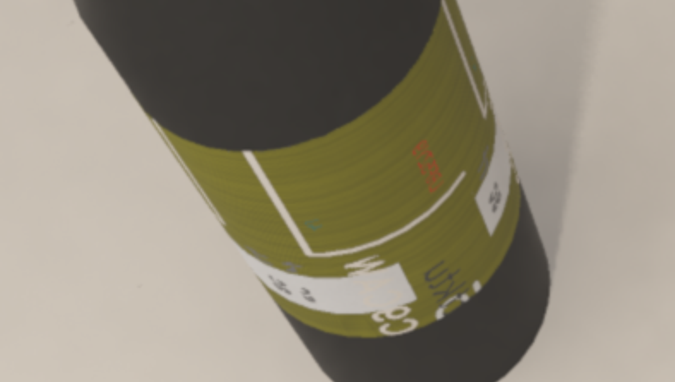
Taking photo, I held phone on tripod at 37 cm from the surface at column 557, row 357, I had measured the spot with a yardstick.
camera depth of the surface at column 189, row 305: 40 cm.
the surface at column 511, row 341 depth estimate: 36 cm.
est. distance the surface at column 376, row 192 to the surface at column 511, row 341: 8 cm.
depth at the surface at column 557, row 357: 37 cm.
